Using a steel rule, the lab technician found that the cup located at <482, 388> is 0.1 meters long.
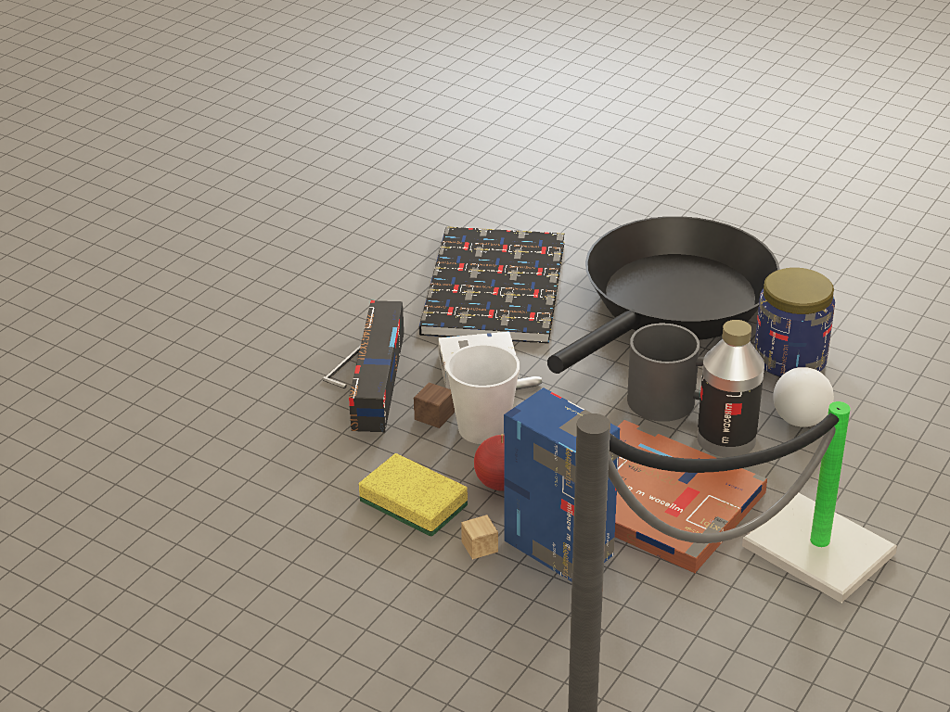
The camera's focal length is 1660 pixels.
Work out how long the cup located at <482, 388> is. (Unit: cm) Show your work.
Actual size = 10.0 cm (given)
Answer: 10.0 cm
